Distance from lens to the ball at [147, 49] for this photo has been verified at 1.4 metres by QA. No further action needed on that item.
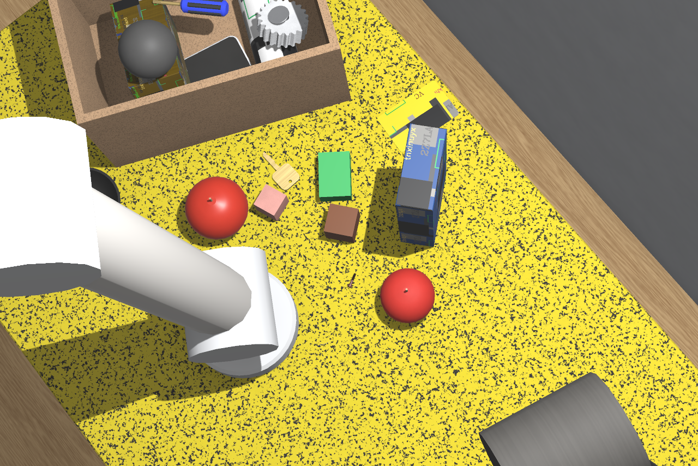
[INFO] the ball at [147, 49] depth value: 1.4 metres
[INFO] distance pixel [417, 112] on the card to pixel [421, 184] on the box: 0.2 metres
